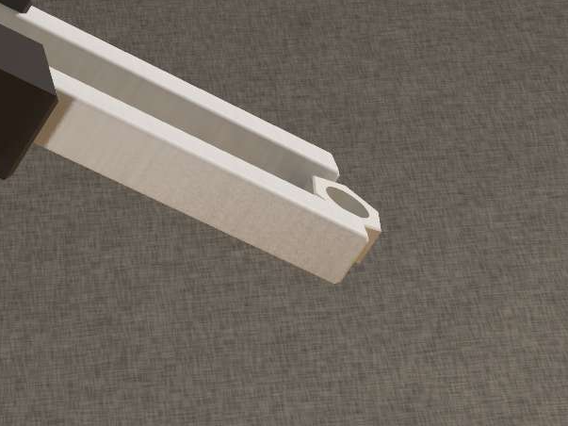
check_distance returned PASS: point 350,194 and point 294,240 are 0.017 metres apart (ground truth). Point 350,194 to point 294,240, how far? 0.017 metres.
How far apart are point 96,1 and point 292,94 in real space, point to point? 0.192 metres.
